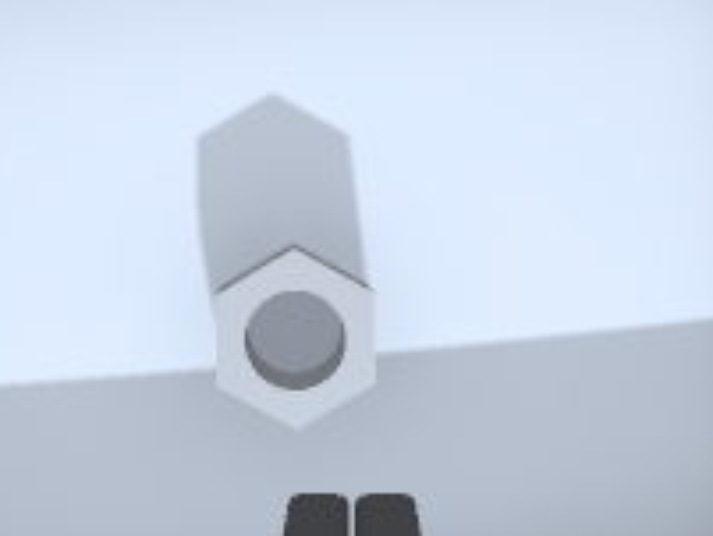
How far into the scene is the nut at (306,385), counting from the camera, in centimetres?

about 18.8 cm

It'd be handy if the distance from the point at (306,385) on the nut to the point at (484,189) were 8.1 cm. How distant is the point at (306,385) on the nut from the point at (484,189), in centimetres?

about 5.8 cm

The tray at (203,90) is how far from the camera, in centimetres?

about 19.3 cm

